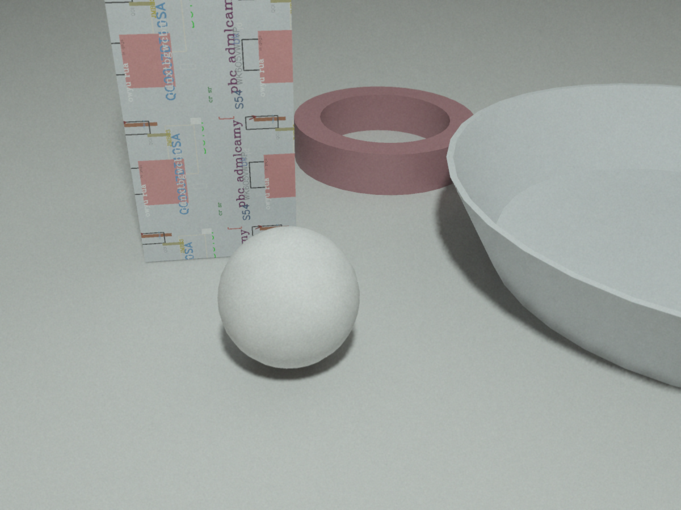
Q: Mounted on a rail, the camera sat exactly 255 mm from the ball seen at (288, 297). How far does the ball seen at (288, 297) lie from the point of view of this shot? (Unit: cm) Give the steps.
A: Distance = 25.5 cm, as given
So the depth is 25.5 cm.
